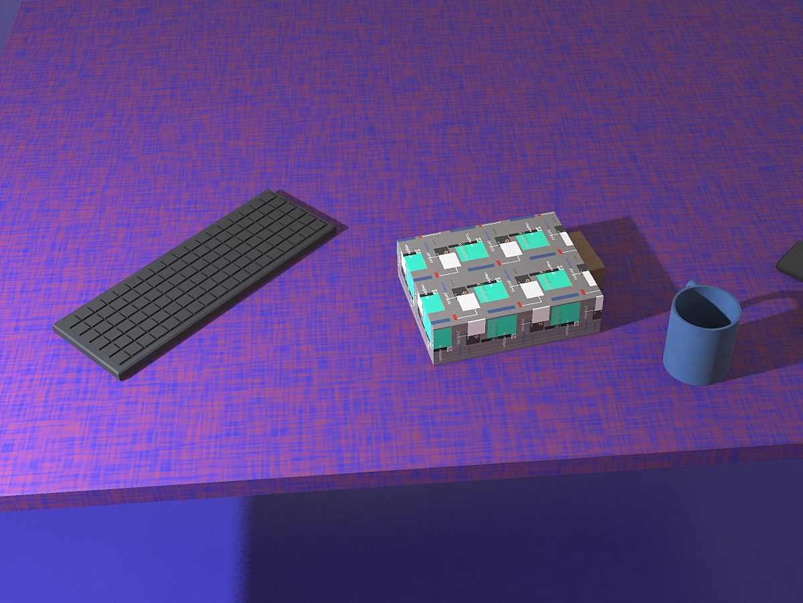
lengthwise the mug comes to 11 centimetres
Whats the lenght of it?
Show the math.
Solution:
Actual size: about 11.0 cm, as given
There's nothing to calculate: the length is 11.0 cm.
